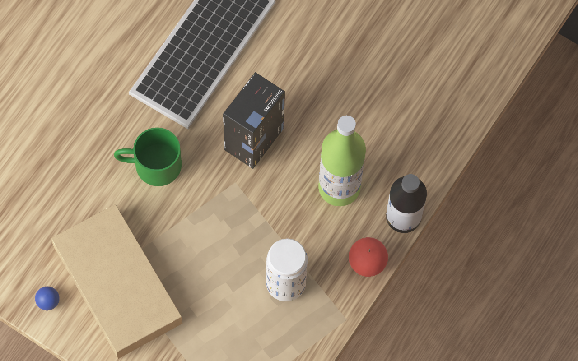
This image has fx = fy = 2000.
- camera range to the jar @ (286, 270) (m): 3.4
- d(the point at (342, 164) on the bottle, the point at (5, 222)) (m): 0.63
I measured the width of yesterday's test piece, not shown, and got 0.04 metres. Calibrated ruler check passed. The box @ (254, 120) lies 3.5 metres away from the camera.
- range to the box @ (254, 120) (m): 3.5
